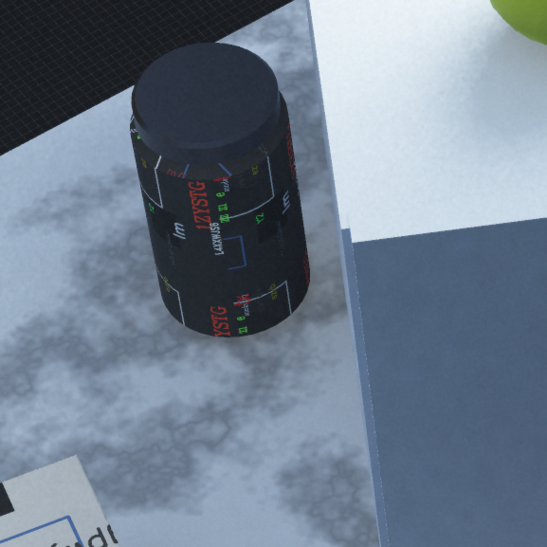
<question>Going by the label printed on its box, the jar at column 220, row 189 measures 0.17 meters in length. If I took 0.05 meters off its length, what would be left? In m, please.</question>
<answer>0.12 meters</answer>
